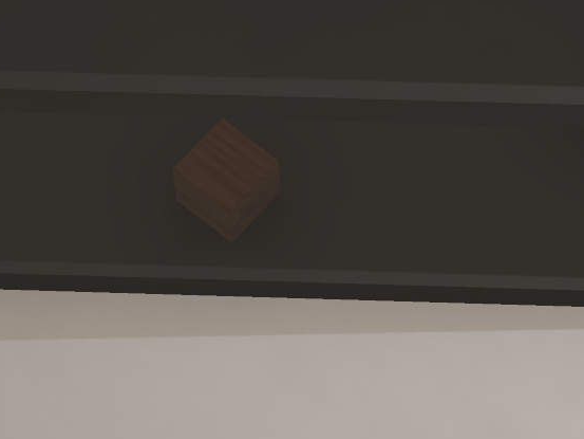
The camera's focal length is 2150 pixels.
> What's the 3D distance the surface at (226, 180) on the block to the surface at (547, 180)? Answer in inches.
5.1 in
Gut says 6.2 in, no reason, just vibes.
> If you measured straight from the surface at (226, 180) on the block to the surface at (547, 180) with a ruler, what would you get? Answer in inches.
5.1 in
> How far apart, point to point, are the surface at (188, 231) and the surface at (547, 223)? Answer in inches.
5.5 in
